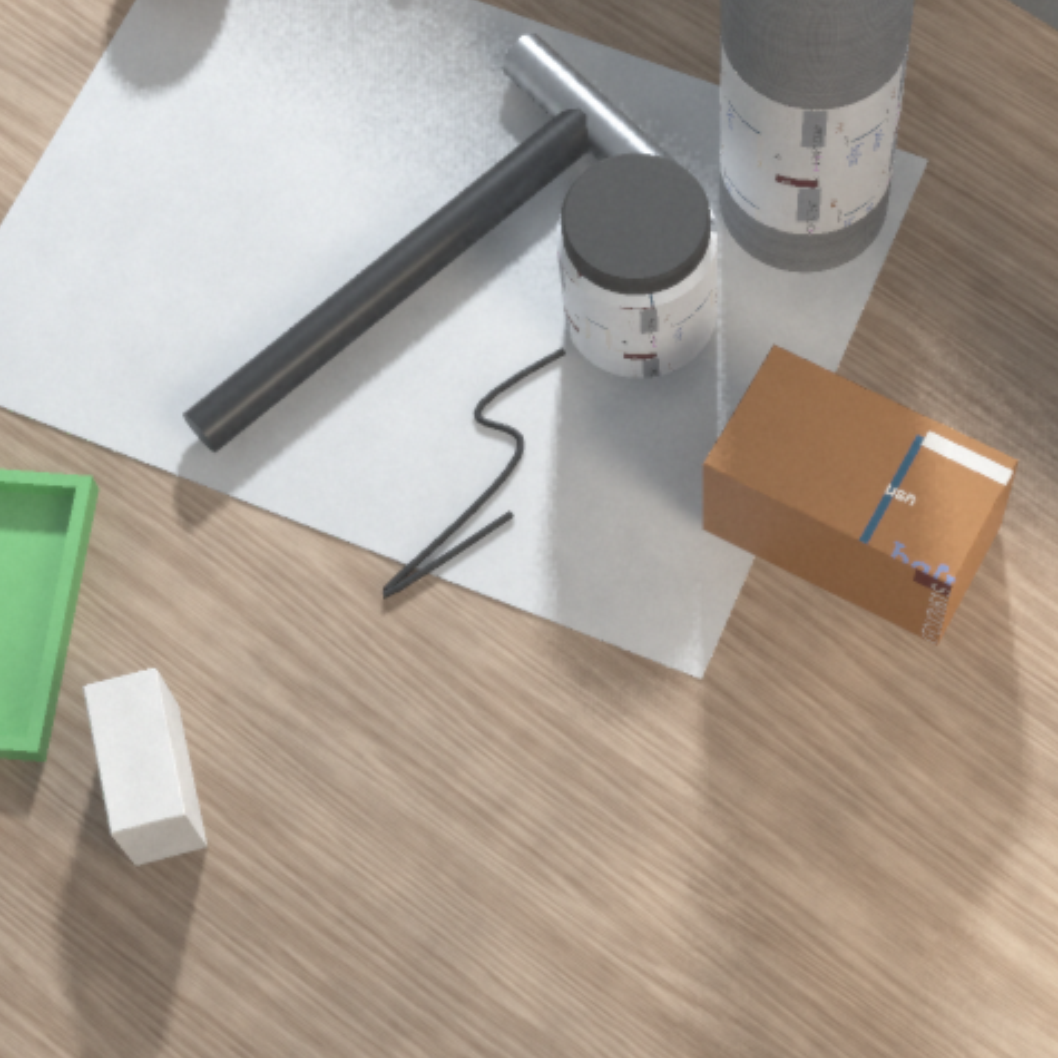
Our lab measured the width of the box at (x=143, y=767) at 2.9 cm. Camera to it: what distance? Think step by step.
Actual span = 2.9 cm (as stated)
Edges: (101, 775), (188, 758)
Apparent span = sqrt((188 - 101)**2 + (775 - 758)**2) = 89 px
Focal length ~ 2500 px
Distance = focal length * actual span / apparent span = 2500 * 2.9 / 89 = 81.5 cm
